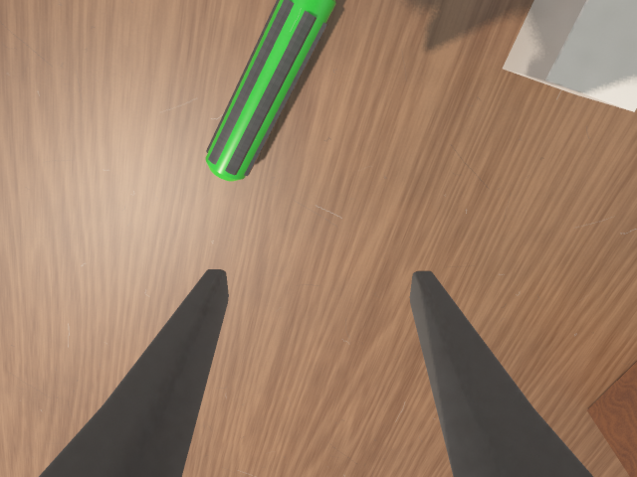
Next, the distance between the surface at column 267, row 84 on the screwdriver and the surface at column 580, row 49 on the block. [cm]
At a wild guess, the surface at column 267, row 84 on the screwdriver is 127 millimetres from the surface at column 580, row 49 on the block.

9.8 centimeters

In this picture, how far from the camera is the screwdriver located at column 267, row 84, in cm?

15.5 centimeters

